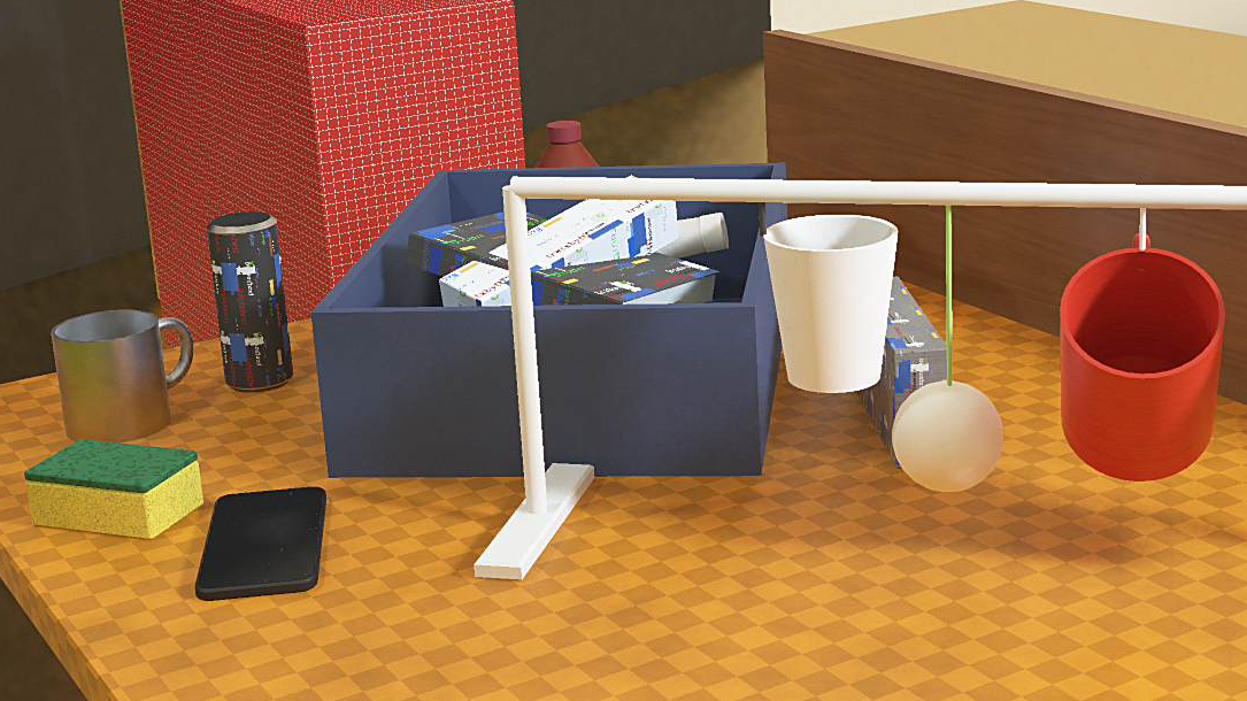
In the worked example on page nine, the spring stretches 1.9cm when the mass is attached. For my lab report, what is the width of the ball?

Approx. 6.5cm

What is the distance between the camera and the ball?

Approx. 116.2cm

